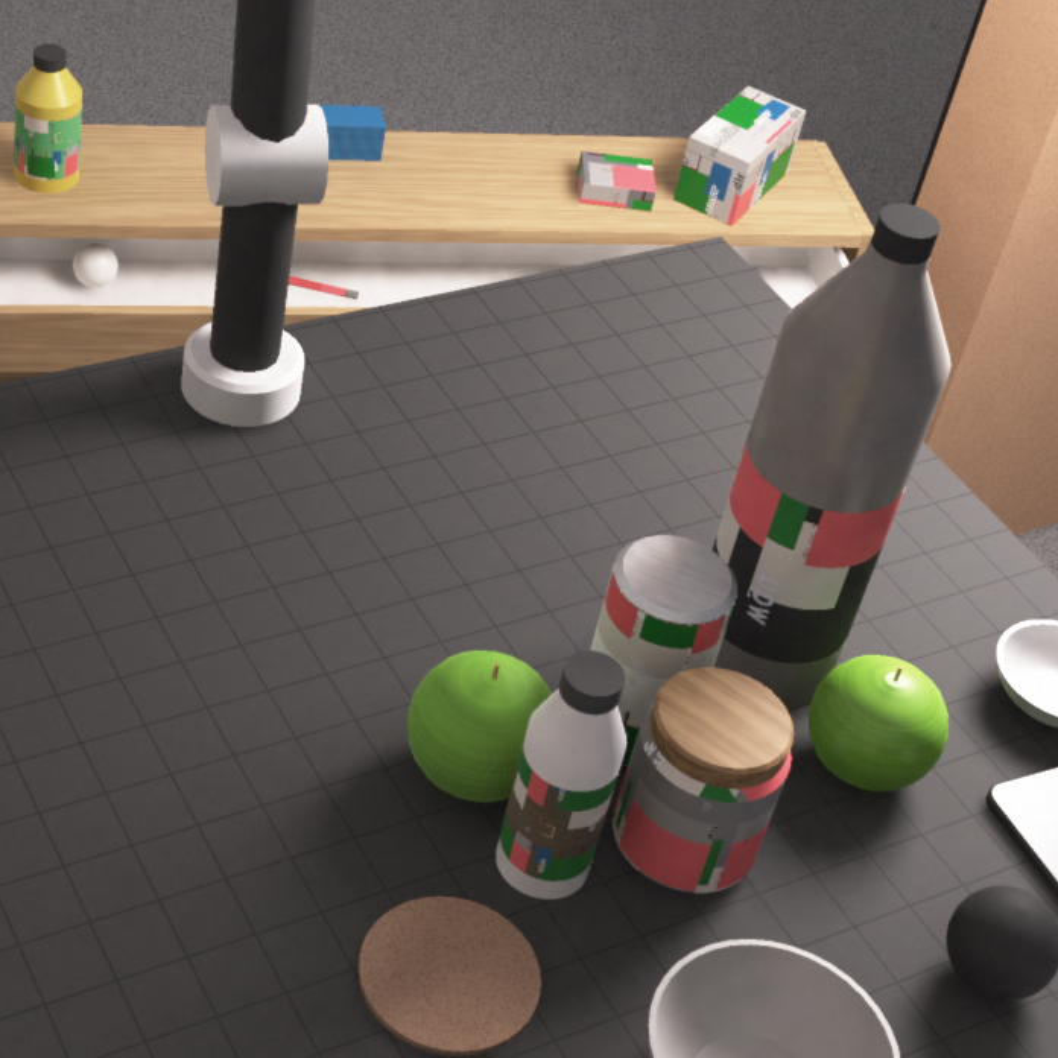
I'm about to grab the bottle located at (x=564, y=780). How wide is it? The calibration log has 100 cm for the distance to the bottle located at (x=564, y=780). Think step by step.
Distance = 100.0 cm (given)
Edge pixels: (518, 761), (614, 787)
Size in the image = √((614 − 518)² + (787 − 761)²) = 99 px
Focal length ≈ 2110 px
Real size = distance × size in the image / focal length = 100.0 × 99 / 2110 = 4.7 cm
